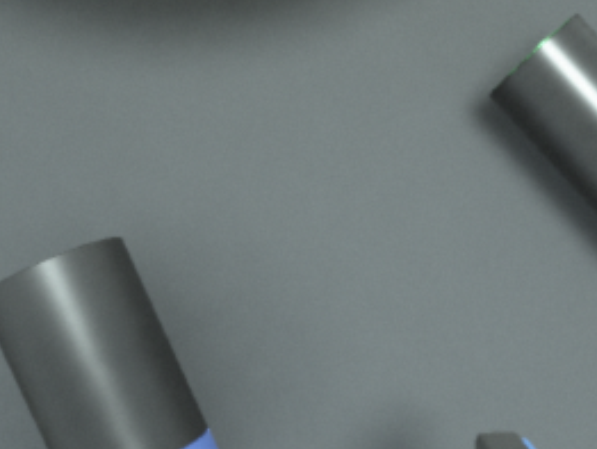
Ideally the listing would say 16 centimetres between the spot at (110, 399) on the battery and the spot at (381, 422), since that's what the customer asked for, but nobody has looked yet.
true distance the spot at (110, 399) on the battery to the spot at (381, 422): 6 centimetres
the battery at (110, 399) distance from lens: 14 centimetres
